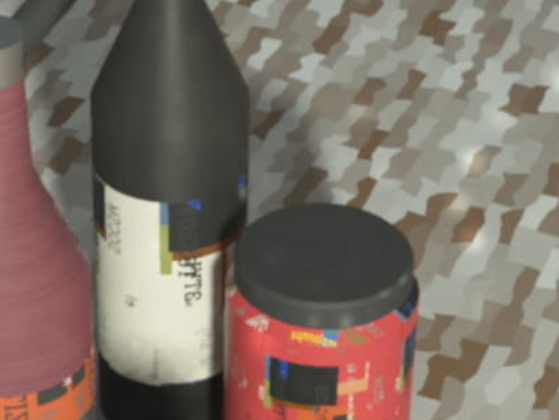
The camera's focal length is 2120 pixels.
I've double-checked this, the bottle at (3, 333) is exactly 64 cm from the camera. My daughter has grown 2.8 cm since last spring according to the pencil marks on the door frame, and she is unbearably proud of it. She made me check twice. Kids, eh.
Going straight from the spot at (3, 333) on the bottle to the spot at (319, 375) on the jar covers 12 cm.
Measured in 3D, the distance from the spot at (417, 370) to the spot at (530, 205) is 13.1 cm.
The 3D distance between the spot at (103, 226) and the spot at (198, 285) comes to 4 cm.
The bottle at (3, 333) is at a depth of 64 cm.
